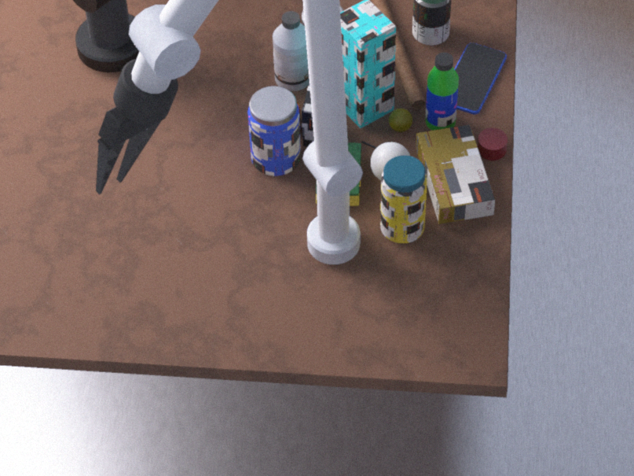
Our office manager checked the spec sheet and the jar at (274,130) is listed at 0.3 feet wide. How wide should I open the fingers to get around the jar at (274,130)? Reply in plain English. No need to estimate: it's 0.3 feet.
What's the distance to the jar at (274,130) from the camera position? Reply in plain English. 10.2 feet.
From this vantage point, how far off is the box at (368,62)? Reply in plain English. 10.4 feet from the camera.
